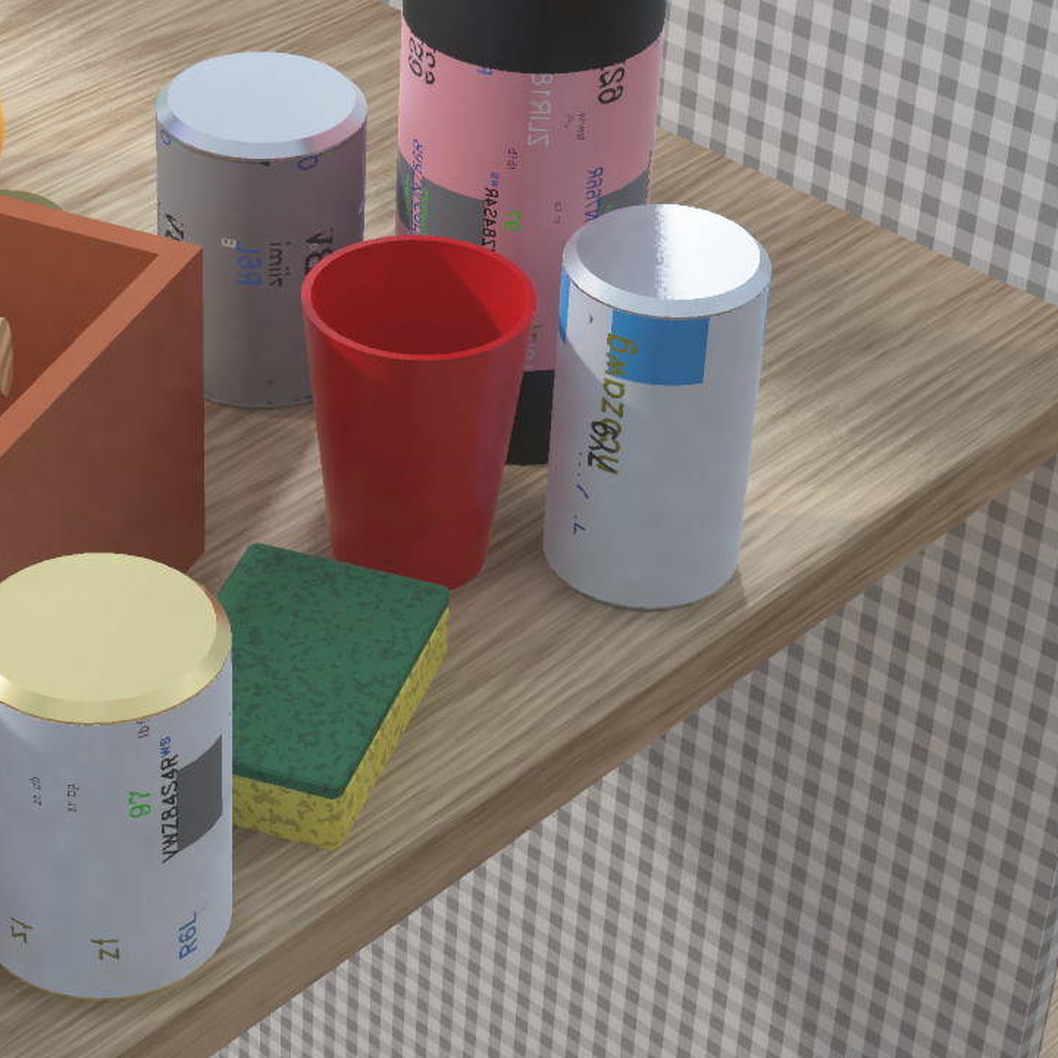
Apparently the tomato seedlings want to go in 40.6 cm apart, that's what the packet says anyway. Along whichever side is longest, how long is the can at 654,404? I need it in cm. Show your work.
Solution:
Distance from the camera ≈ 104.1 cm
Edge pixels: (642, 609), (671, 205)
Size in the image = √((671 - 642)² + (609 - 205)²) = 405 px
Focal length ≈ 3200 px
Real size = distance from the camera · size in the image / focal length = 104.1 · 405 / 3200 = 13.2 cm
